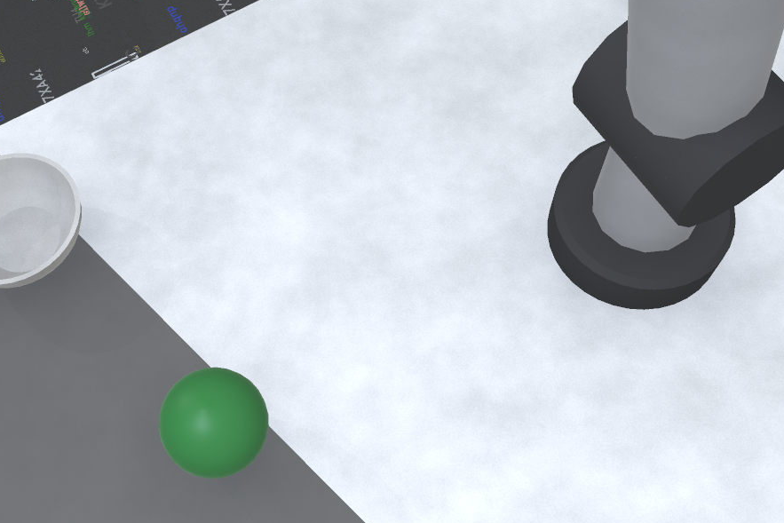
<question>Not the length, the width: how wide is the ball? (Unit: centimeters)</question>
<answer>approximately 5.5 centimeters</answer>
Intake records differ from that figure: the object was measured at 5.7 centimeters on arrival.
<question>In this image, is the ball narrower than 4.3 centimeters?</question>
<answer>nope</answer>
